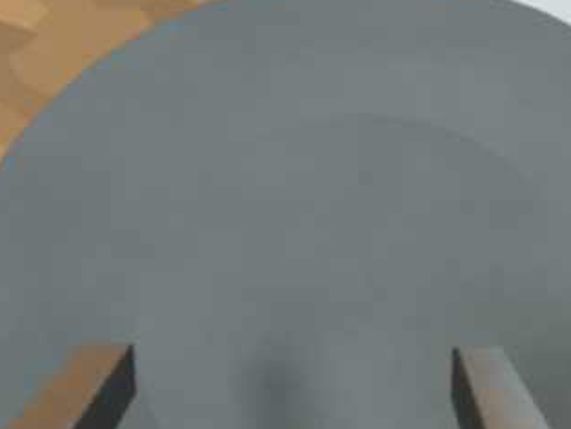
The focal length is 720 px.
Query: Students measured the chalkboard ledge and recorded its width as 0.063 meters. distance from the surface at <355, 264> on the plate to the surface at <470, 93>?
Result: About 0.084 meters.
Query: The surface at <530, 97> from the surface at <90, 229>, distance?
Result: About 0.168 meters.
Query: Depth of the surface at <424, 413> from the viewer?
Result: About 0.222 meters.
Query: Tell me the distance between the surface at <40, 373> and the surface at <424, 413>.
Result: About 0.118 meters.
